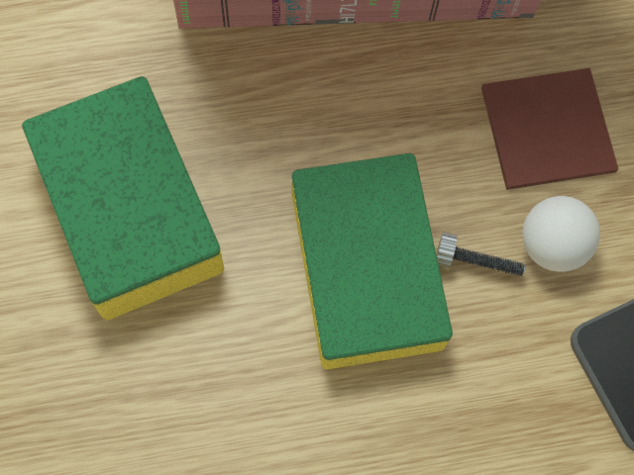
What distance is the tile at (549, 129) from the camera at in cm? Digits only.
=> 60.3
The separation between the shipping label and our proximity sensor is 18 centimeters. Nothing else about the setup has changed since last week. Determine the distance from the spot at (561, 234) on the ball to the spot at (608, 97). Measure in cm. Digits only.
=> 11.1
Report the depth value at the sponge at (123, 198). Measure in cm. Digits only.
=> 54.8
